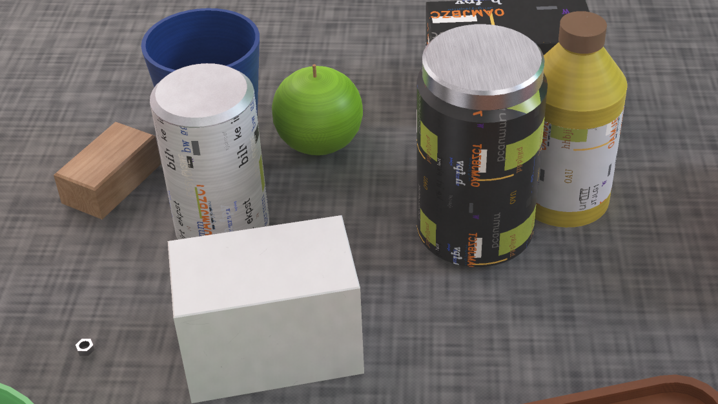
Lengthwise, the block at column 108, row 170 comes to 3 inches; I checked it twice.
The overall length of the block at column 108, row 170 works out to 3 inches.
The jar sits 26.6 inches from the camera.
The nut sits 27.6 inches from the camera.
